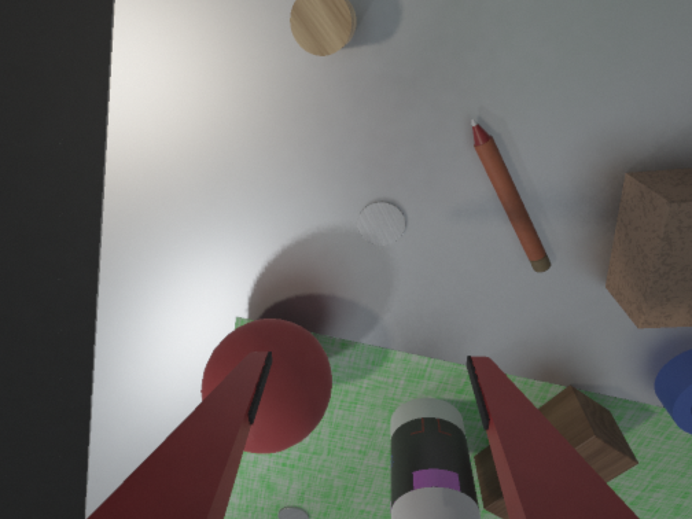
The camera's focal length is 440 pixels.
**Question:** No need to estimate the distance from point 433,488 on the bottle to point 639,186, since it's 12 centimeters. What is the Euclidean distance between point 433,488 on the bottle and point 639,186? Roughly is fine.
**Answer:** 12 centimeters

